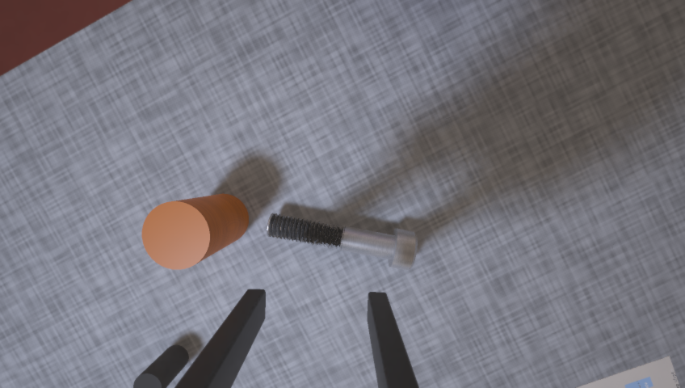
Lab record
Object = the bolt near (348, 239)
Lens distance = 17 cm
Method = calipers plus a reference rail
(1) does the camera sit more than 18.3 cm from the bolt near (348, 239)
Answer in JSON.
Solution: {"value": false}
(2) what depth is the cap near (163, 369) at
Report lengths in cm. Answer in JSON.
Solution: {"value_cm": 17.4}
